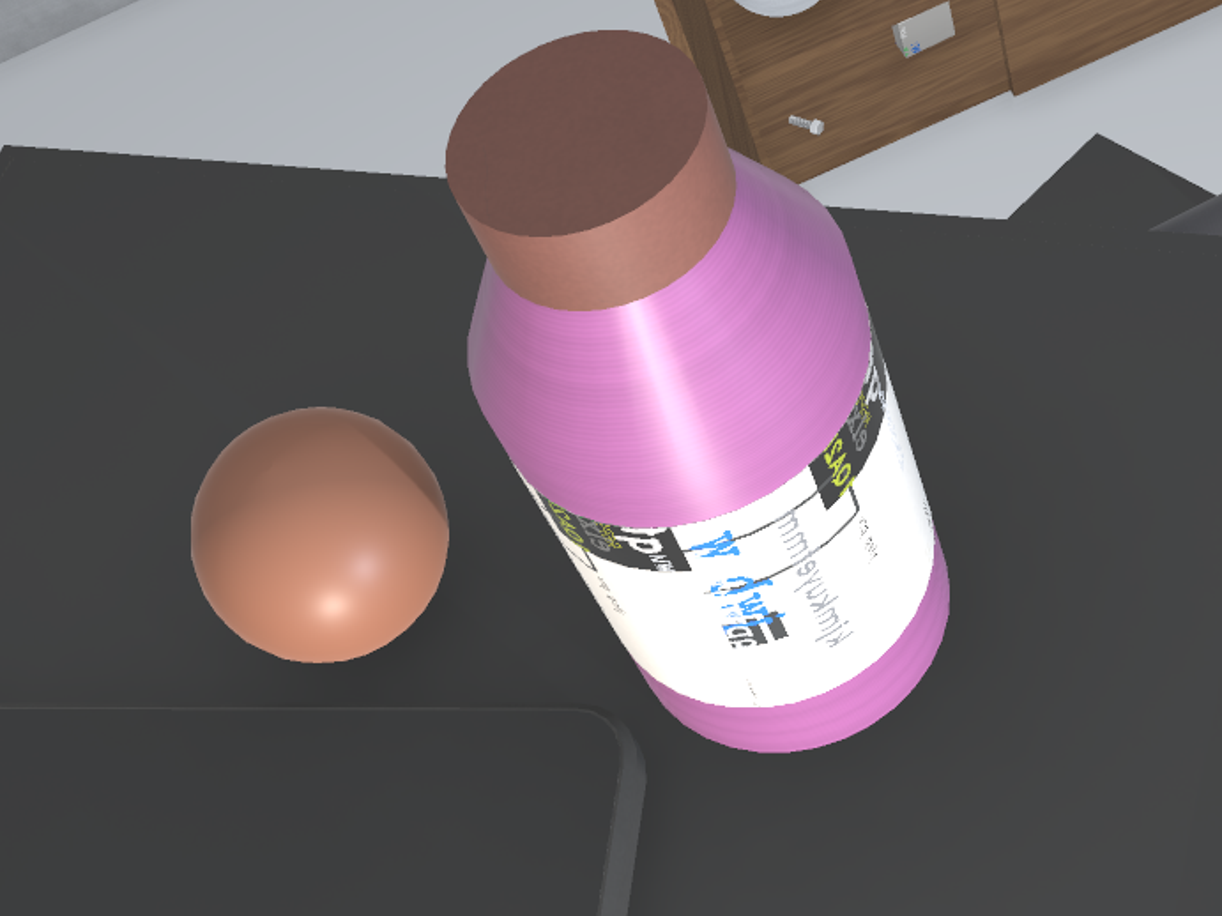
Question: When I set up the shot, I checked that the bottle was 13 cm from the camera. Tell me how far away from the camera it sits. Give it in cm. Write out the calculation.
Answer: Distance = 13.0 cm (your figure)
So the depth is 13.0 cm.
